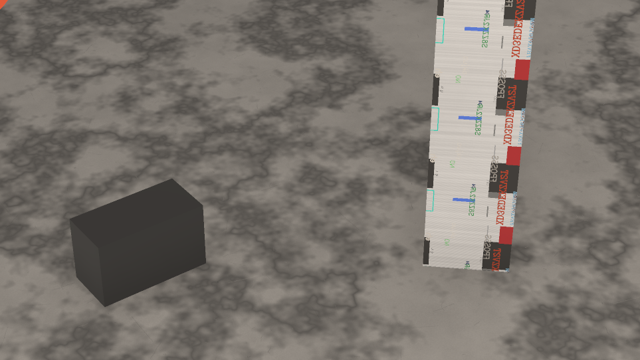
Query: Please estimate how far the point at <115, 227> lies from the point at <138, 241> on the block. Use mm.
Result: Around 18 mm, point to point.
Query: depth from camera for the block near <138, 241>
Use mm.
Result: I'd say 915 mm.
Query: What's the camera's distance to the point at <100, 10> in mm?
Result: Somewhere near 1275 mm.
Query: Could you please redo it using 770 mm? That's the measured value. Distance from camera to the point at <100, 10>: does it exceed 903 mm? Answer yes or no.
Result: No
